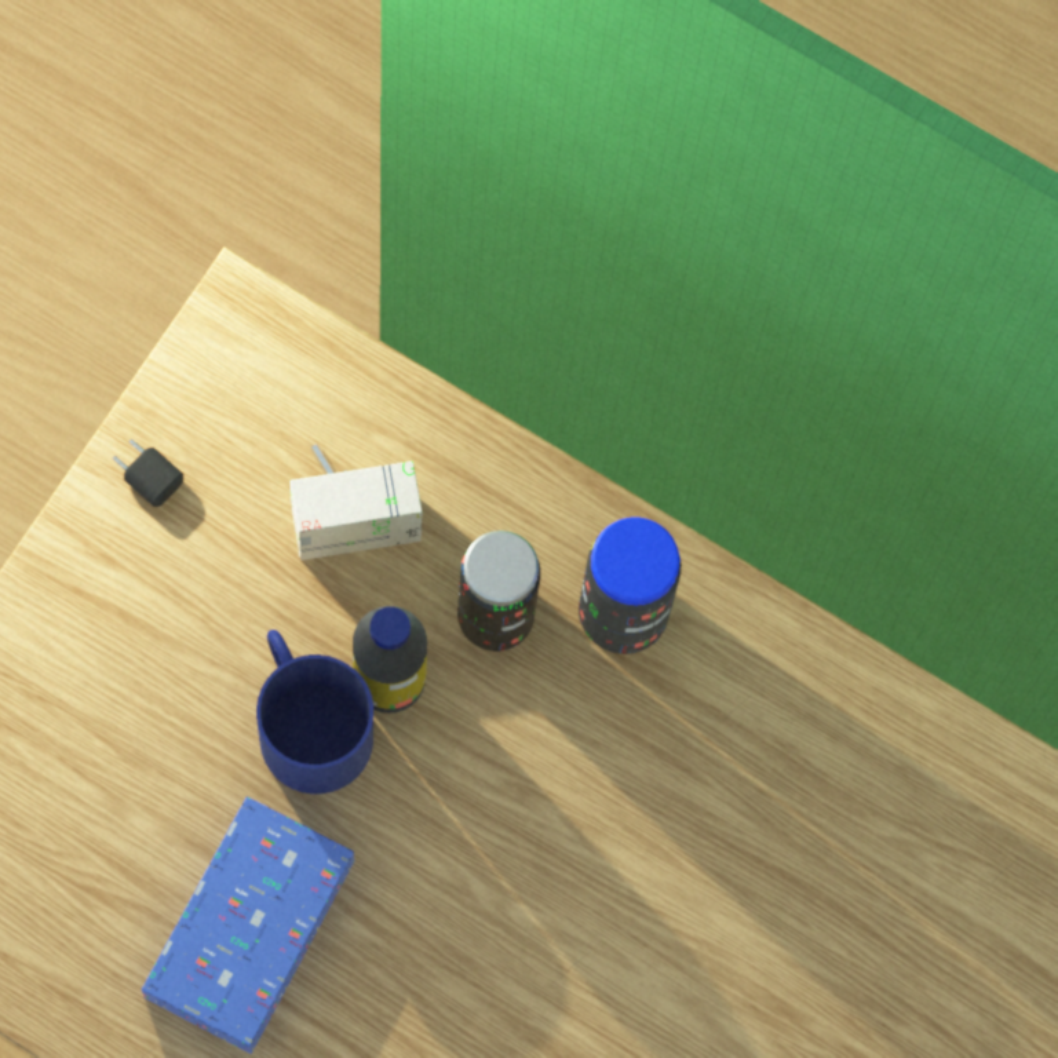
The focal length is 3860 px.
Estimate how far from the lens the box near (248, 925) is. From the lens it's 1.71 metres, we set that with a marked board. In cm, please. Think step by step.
Depth = 171.0 cm (your figure)
There's nothing to calculate: the depth is 171.0 cm.
